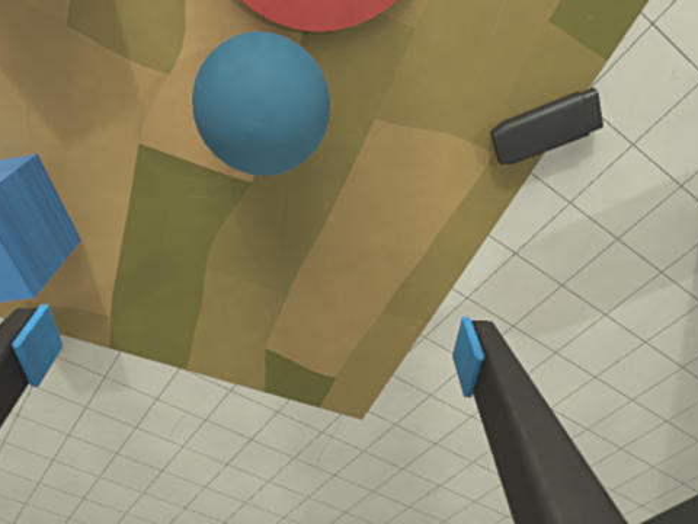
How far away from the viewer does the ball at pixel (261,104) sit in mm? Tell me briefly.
Maybe 178 millimeters.
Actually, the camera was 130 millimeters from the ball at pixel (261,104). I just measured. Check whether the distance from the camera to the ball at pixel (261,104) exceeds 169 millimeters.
Nope.
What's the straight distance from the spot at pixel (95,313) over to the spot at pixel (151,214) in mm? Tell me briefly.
Straight line: 62 millimeters.
